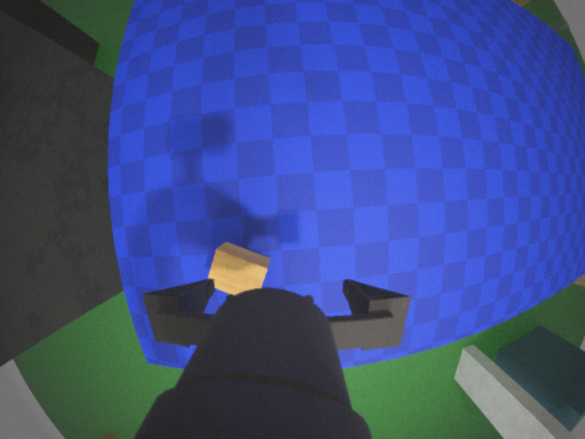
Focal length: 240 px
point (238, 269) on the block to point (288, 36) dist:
28 centimetres
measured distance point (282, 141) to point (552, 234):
52 centimetres
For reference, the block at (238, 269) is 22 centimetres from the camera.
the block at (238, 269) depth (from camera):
22 centimetres
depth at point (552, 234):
26 centimetres
